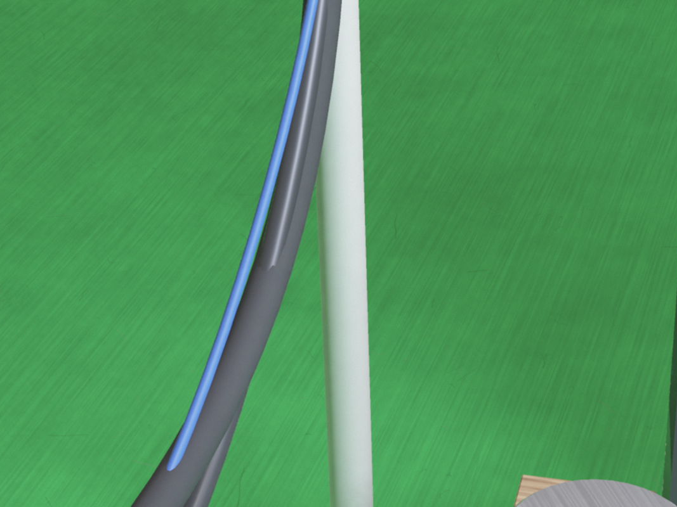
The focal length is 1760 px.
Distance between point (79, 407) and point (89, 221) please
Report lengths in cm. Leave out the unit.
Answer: 20
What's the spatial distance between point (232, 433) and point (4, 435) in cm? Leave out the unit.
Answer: 33
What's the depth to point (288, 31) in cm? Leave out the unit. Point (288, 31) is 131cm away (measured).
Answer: 131
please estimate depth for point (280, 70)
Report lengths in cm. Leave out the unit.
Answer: 125
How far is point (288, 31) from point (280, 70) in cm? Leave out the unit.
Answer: 7
